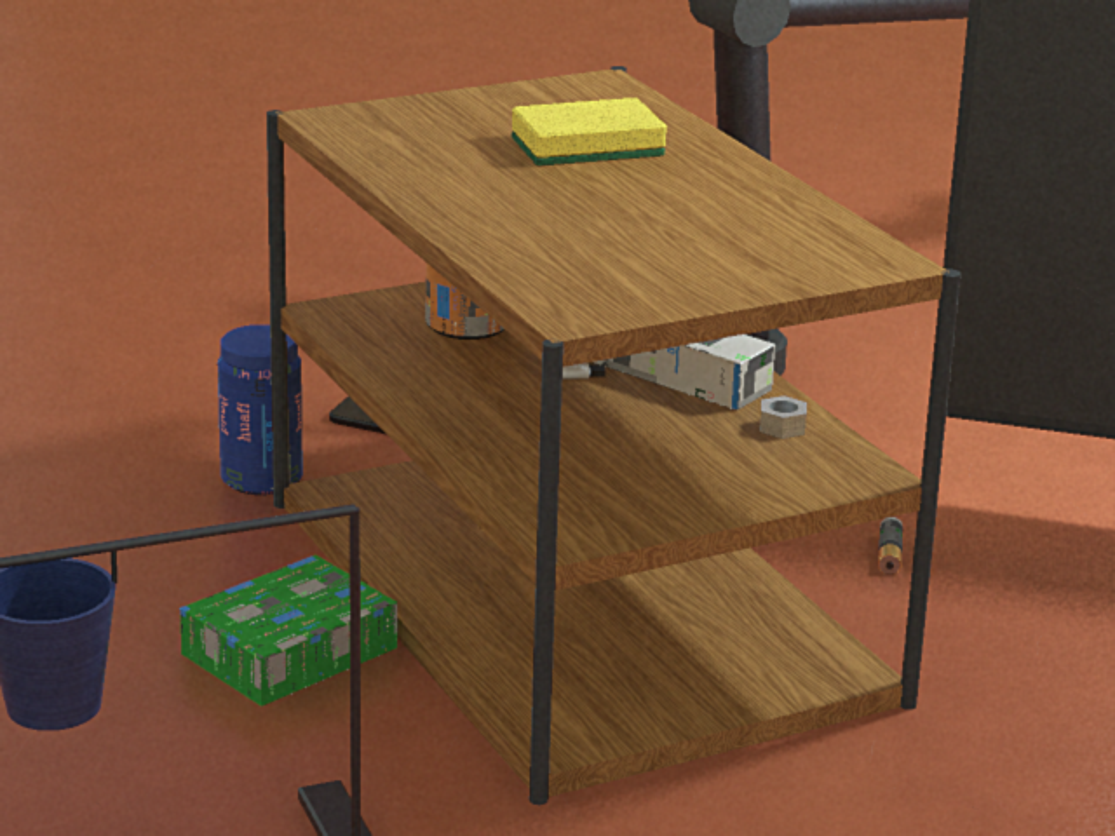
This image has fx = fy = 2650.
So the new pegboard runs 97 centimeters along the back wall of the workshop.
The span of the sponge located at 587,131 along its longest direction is 11 centimeters.
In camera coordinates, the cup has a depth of 152 centimeters.
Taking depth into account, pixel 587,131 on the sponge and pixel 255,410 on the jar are 39 centimeters apart.
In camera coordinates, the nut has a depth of 188 centimeters.
